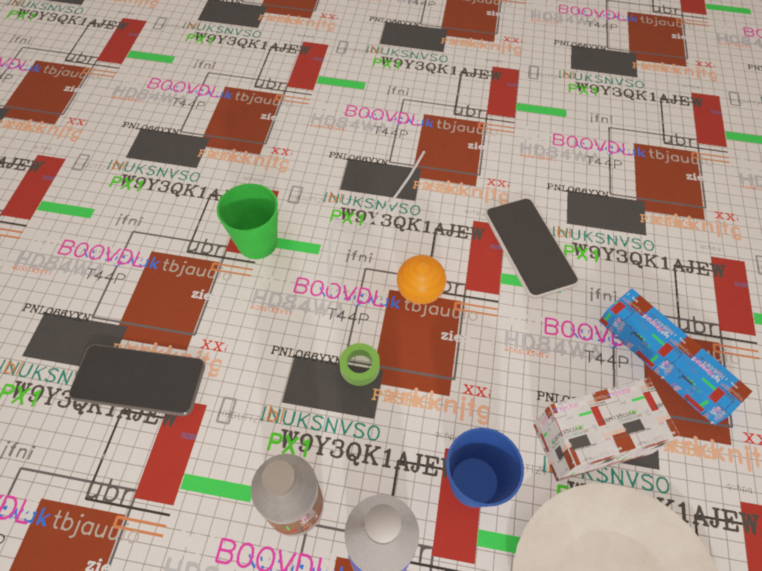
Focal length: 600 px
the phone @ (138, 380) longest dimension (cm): 15.4
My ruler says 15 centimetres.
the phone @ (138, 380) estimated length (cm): 15
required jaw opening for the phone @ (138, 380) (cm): 7.2
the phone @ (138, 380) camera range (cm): 72.1
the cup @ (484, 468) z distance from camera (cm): 67.9
